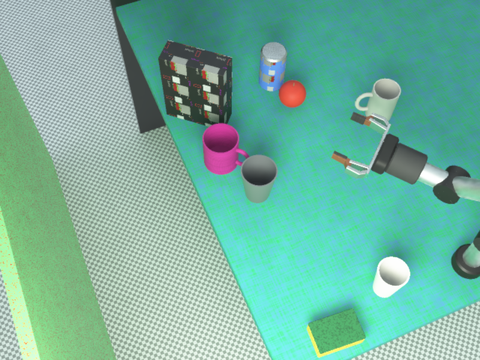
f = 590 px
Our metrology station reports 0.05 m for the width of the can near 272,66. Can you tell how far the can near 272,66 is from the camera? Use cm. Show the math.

Actual size = 5.0 cm (your figure)
Opposite edges: (259, 65), (284, 67)
Size in pixels = √((284 - 259)² + (67 - 65)²) = 25 px
Depth = focal length × actual size / size in pixels = 590 × 5.0 / 25 = 118.0 cm
